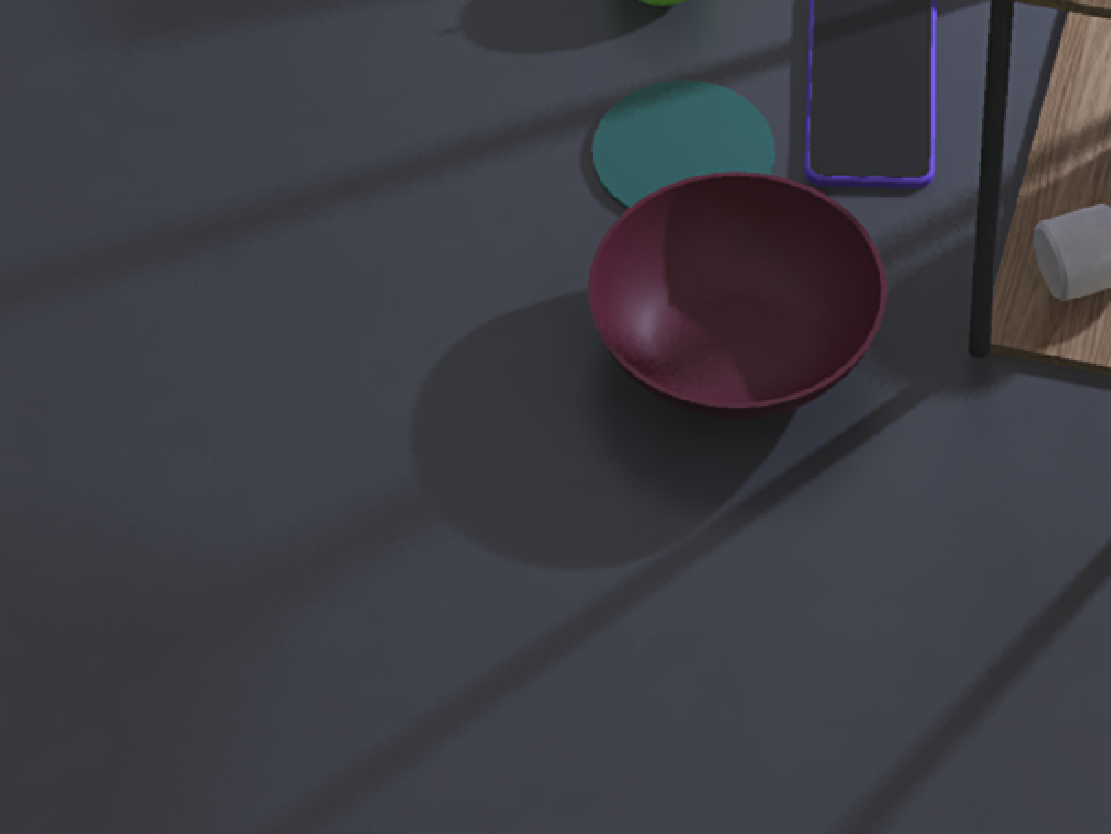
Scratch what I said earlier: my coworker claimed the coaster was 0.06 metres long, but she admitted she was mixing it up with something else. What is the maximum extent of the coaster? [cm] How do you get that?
Depth ≈ 295.8 cm
Endpoints: (593, 157), (763, 116)
Size in the image = √((763 - 593)² + (157 - 116)²) = 175 px
Focal length ≈ 5310 px
True size = depth × size in the image / focal length = 295.8 × 175 / 5310 = 9.7 cm
